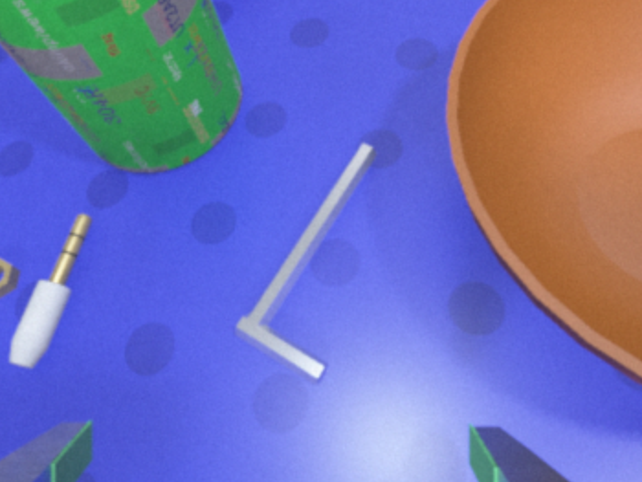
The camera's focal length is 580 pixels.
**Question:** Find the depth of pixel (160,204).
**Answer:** I'd estimate 240 mm.

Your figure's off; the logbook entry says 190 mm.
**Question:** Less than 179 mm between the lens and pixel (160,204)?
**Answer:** no

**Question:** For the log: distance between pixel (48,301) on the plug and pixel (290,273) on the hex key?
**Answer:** 71 mm

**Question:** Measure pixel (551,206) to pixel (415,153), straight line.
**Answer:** I get 44 mm.

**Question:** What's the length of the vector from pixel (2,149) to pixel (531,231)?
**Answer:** It comes to 183 mm.

